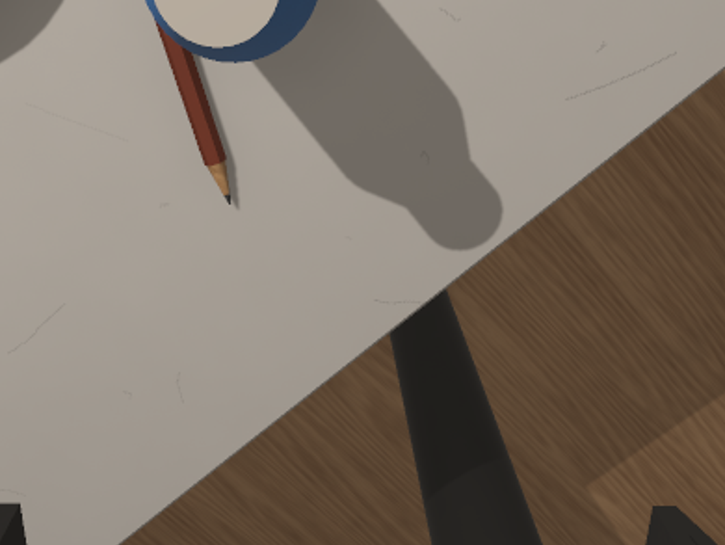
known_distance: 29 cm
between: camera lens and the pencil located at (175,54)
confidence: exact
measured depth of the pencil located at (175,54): 29 cm.
